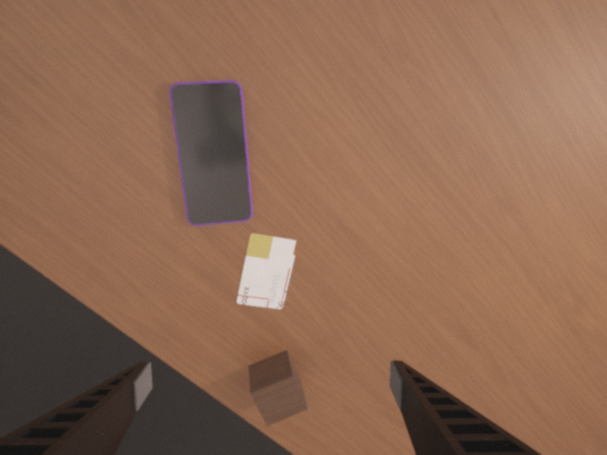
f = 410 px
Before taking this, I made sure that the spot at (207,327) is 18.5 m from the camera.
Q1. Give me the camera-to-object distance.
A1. I think there's been a mix-up: it looks like 18.5 inches, not 18.5 m.

